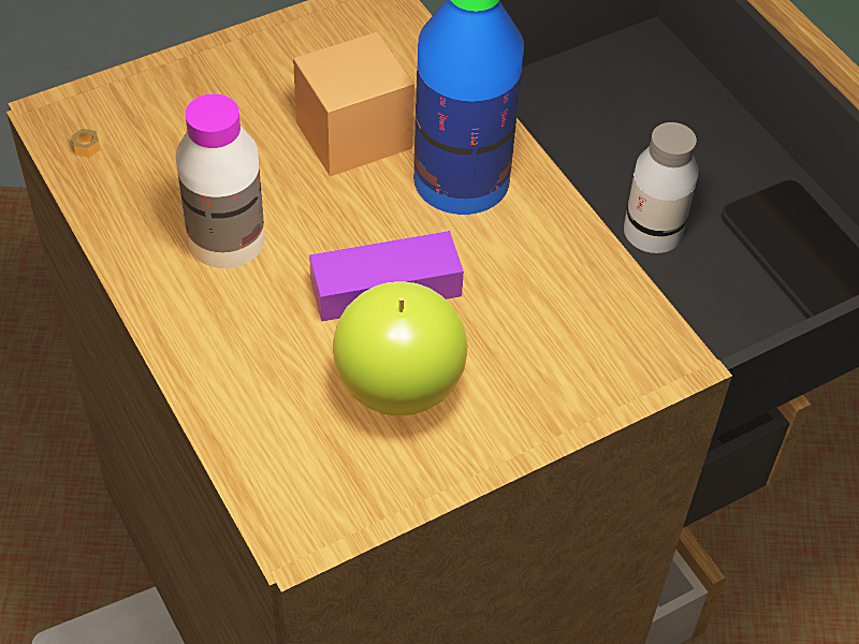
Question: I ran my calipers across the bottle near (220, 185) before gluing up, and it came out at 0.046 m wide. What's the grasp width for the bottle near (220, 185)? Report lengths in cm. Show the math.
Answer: Physical size ≈ 4.6 cm (from the question)
So the width is 4.6 cm.
